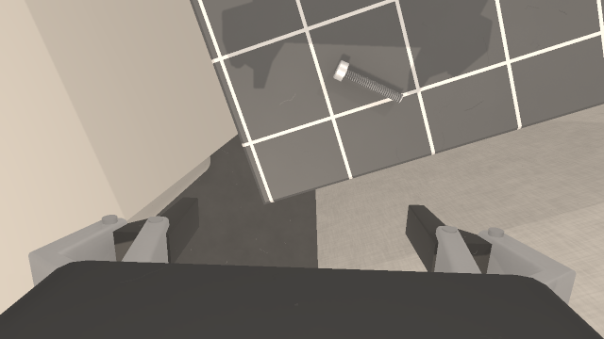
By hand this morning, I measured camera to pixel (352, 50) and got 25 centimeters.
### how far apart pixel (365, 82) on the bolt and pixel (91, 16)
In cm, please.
42.3 centimeters

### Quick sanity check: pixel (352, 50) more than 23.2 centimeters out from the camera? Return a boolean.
true

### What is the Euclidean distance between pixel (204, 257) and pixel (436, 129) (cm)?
It comes to 113.8 centimeters.

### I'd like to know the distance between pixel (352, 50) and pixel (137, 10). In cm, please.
I get 53.5 centimeters.

